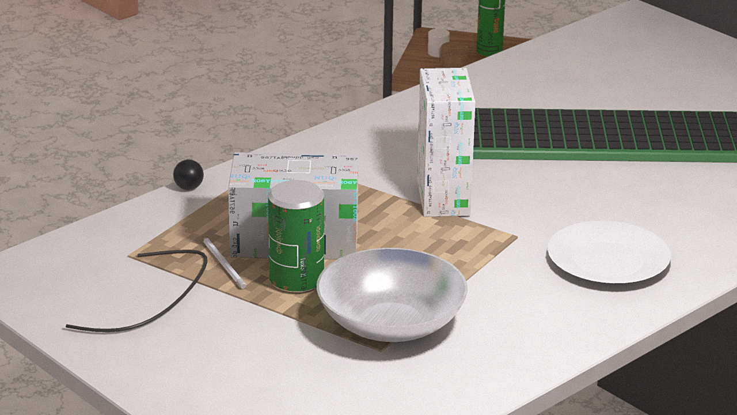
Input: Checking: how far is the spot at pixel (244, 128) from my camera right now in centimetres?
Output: The depth is 439cm.
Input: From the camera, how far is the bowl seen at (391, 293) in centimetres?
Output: 237cm.
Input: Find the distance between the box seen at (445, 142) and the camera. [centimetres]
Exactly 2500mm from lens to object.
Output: The answer is 250cm.
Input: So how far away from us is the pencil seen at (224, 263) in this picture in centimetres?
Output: Depth: 243cm.
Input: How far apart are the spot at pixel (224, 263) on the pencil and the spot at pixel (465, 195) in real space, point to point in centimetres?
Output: I get 33cm.
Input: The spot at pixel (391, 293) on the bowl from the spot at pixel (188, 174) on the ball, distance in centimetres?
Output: Straight line: 36cm.
